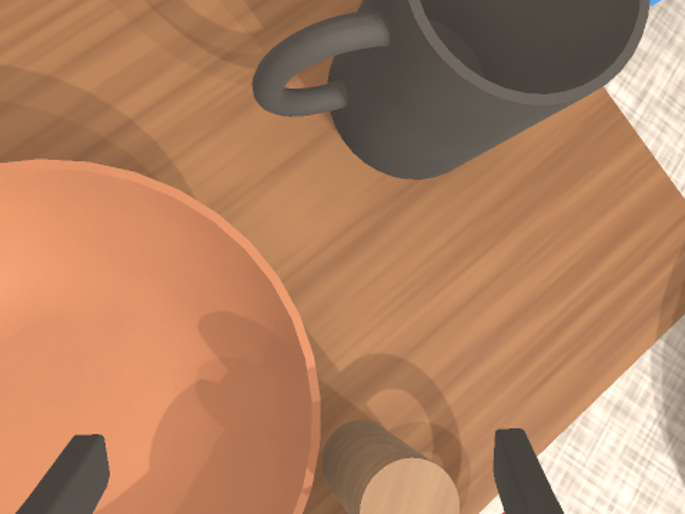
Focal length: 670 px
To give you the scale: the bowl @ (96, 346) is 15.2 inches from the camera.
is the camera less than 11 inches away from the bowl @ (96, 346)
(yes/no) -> No
